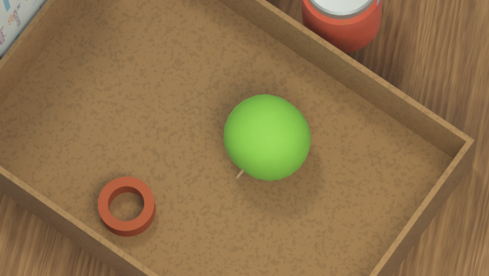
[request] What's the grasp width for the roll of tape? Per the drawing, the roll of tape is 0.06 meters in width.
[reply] 0.06 meters.
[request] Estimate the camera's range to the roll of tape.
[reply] 3.37 meters.
